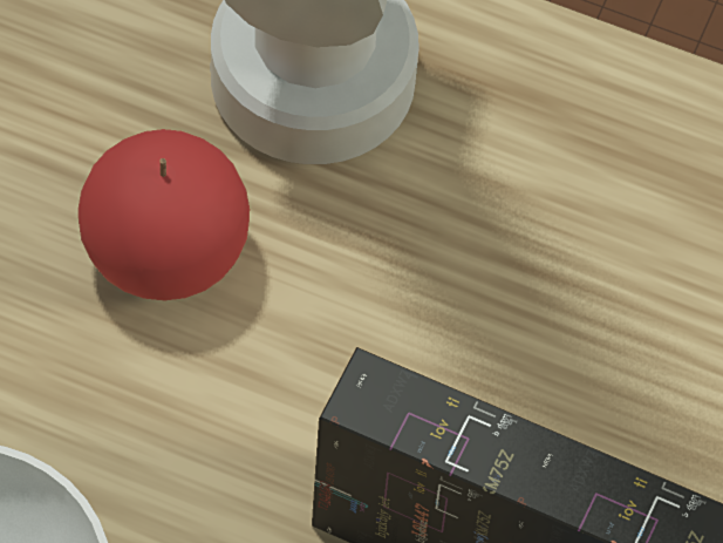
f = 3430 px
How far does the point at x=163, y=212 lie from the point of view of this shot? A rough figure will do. 1.3 meters
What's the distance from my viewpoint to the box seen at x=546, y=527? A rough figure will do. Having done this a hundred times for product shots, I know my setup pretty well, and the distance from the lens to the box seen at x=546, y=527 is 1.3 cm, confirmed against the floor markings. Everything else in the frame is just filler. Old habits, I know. 1.3 cm can't be right. It looks like about 1.3 meters.
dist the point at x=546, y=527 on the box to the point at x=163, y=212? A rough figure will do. 0.2 meters
